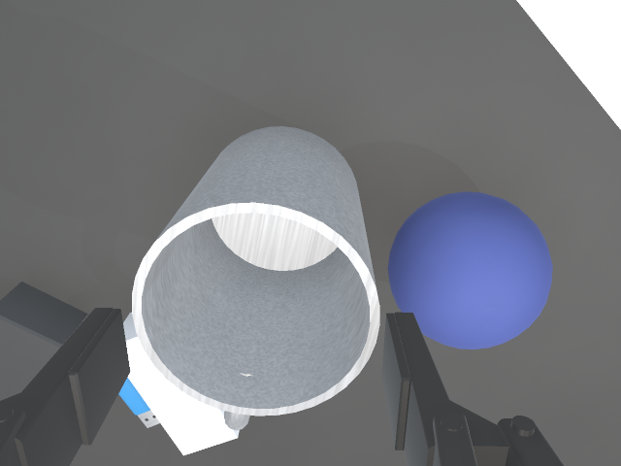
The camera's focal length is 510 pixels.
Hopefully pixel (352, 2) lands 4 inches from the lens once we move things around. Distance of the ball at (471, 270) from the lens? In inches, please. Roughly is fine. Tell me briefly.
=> Somewhere near 8 inches.
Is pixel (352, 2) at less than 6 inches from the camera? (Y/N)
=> N
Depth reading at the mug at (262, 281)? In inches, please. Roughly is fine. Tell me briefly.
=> 10 inches.
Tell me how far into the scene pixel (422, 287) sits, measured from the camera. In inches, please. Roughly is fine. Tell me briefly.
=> 8 inches, roughly.
